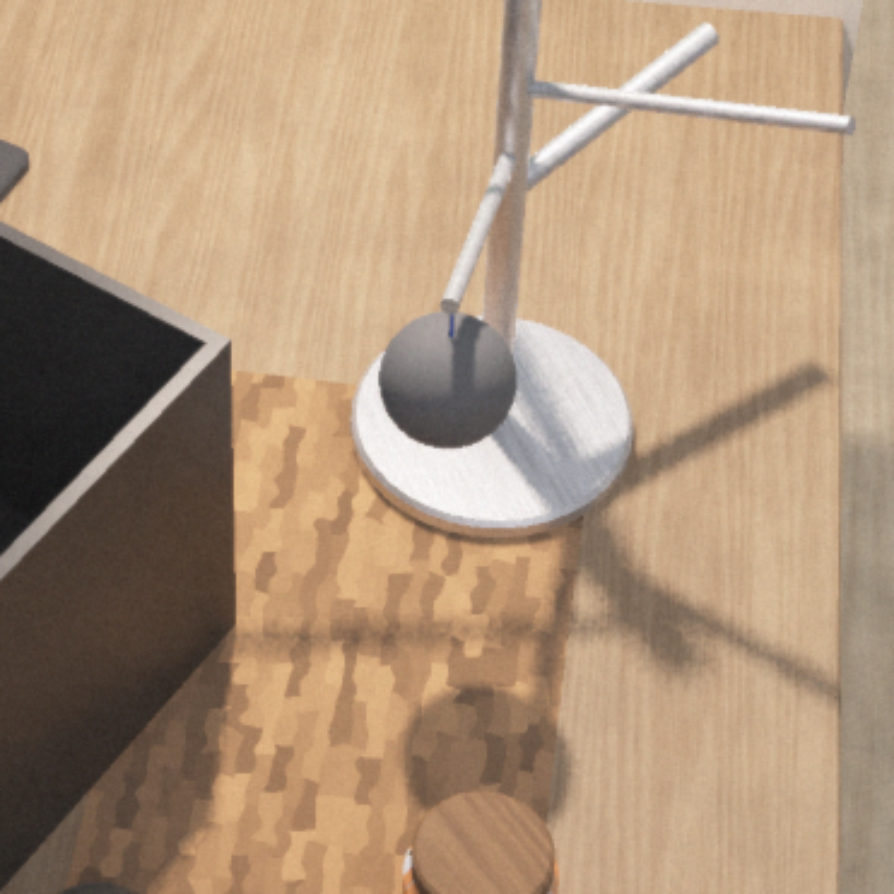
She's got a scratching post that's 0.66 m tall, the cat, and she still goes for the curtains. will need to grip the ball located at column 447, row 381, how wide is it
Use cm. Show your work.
Depth ≈ 145.6 cm
Edge pixels: (379, 379), (516, 379)
Size in pixels = 516 - 379 = 137 px
Focal length ≈ 3060 px
True size = depth · size in pixels / focal length = 145.6 · 137 / 3060 = 6.5 cm
